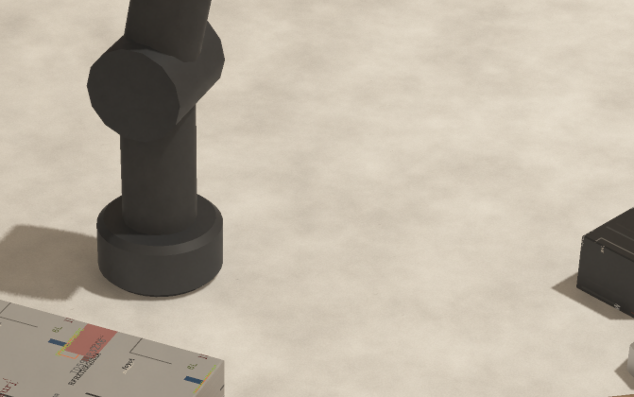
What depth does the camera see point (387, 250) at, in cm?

About 118.5 centimeters

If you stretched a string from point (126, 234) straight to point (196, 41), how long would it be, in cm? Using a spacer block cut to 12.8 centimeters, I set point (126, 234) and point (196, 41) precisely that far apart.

12.8 centimeters

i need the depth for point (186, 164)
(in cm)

About 111.2 centimeters

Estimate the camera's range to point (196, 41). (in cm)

About 106.9 centimeters

